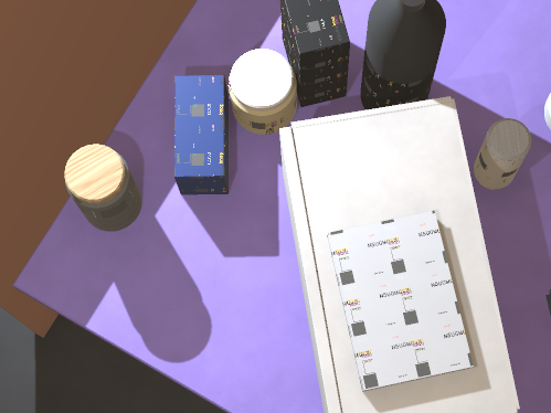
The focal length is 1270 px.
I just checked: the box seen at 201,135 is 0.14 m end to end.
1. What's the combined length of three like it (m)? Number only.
0.42
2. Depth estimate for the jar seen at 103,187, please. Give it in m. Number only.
1.4
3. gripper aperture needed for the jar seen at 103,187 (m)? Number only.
0.07
